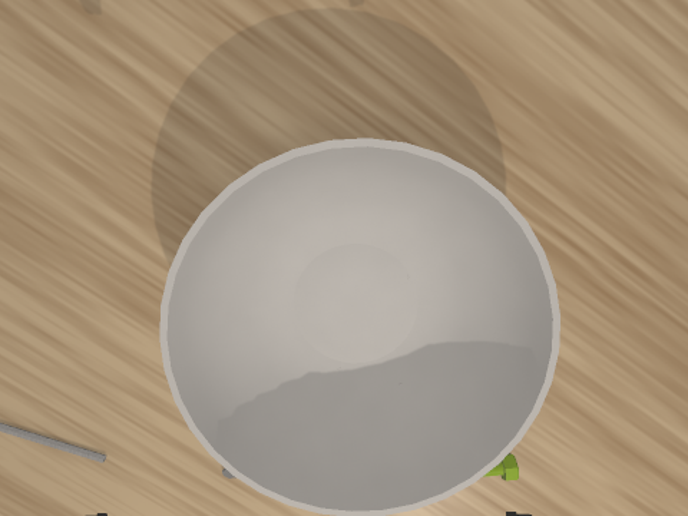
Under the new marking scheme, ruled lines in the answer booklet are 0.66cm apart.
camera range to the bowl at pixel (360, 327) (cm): 23
